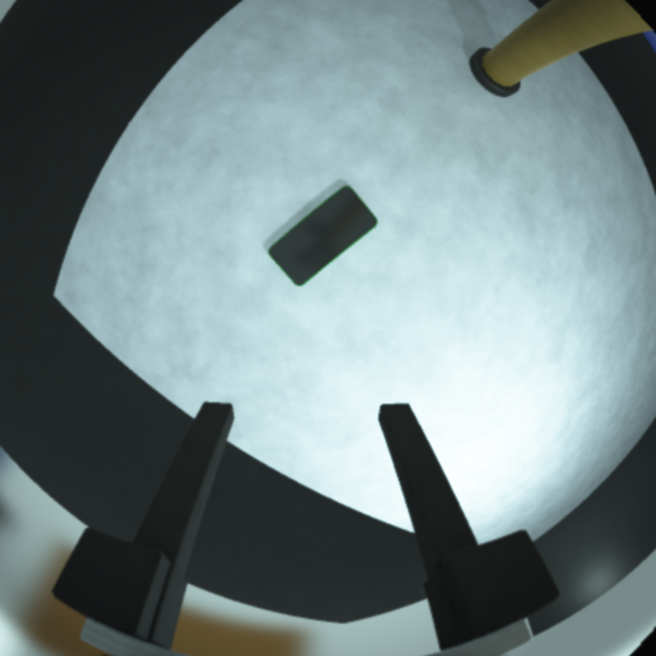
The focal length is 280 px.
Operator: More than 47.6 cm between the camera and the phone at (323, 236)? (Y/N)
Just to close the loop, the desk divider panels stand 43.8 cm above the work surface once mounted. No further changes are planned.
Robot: N
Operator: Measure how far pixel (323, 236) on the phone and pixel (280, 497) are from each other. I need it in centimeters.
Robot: approx 185 cm
